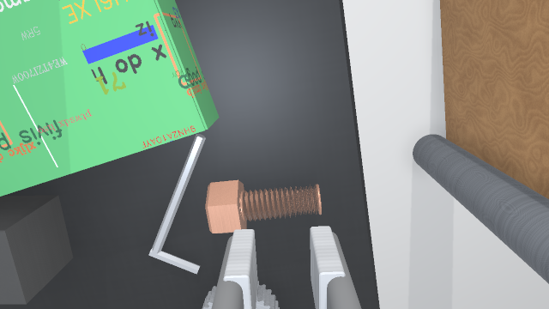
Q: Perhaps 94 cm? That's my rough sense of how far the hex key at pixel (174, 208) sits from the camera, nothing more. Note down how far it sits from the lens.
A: Around 18.9 cm
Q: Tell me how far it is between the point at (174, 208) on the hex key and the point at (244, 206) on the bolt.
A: Around 4.2 cm
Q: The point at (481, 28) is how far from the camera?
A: Around 63.1 cm
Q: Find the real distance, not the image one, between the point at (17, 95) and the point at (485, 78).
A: Around 71.3 cm
